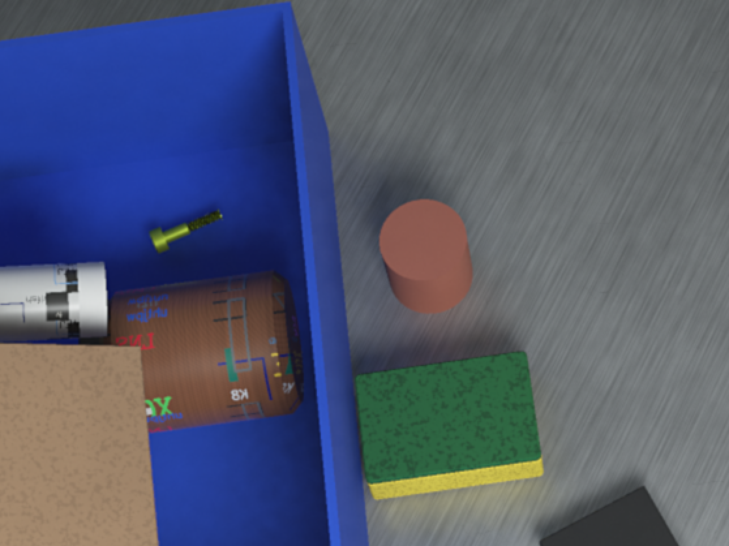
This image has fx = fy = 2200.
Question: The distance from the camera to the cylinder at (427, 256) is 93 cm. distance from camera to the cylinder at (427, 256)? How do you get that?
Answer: Distance from the camera = 93.0 cm (as stated)
There's nothing to calculate: the depth is 93.0 cm.
